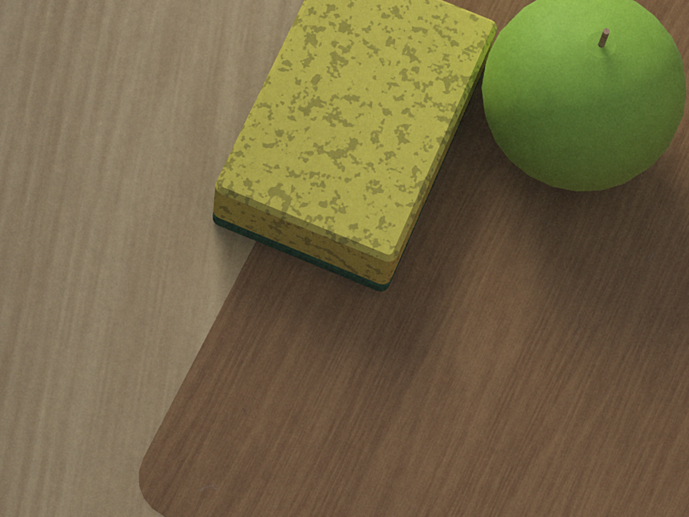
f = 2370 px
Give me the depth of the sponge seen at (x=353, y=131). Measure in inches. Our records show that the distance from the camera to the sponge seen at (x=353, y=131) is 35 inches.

35 inches

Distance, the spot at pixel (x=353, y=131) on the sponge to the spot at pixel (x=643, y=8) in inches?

4.7 inches

